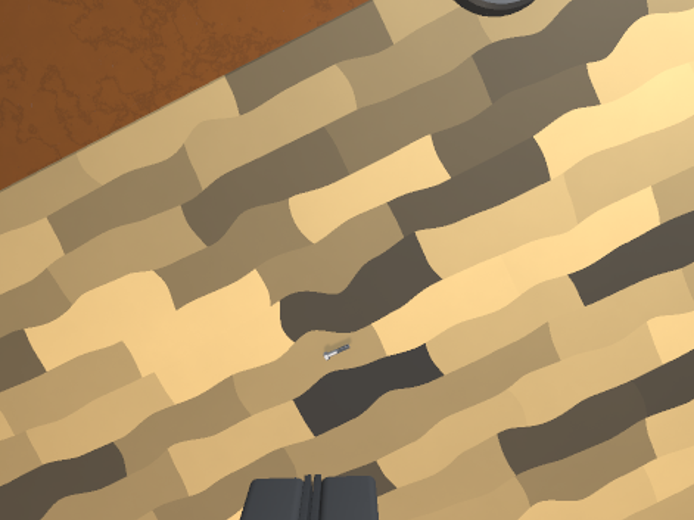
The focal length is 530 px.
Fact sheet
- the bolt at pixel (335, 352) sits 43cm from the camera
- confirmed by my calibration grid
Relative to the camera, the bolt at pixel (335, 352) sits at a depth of 43cm.
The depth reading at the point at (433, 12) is 39.7cm.
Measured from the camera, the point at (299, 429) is 44.5cm away.
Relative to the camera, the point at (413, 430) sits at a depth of 44.4cm.
